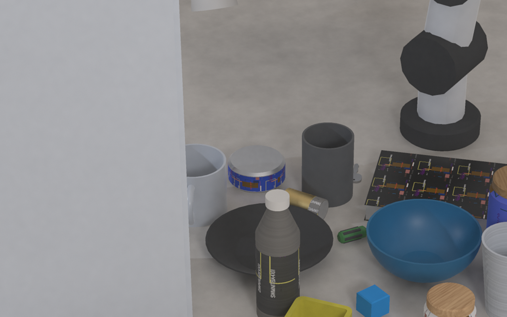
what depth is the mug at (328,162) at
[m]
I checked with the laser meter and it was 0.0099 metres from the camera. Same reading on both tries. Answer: Roughly 2.15 metres. The 0.0099 metres figure must have the wrong number or unit.
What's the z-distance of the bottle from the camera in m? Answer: About 1.91 metres.
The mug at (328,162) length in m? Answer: About 0.11 metres.
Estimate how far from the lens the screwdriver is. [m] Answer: About 2.11 metres.
